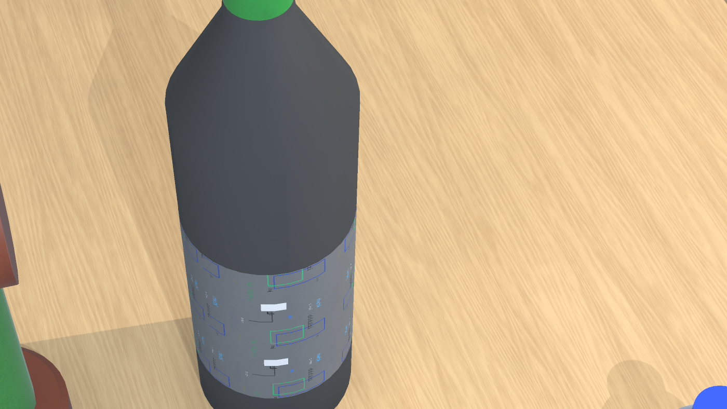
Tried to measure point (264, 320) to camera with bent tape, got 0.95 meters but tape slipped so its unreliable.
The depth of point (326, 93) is 0.619 meters.
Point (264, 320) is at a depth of 0.709 meters.
